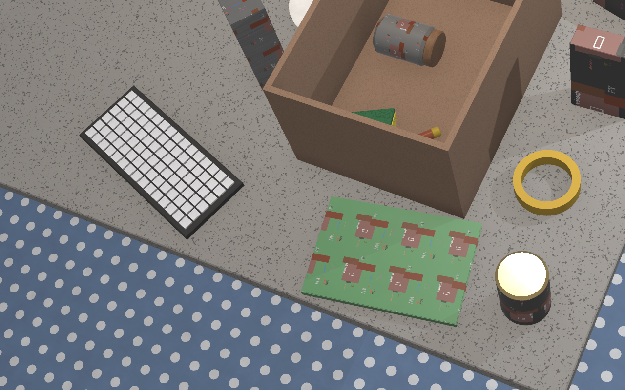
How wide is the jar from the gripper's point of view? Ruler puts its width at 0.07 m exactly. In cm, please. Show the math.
Real size ≈ 7.0 cm, as given
No estimate is needed, so the answer is 7.0 cm.
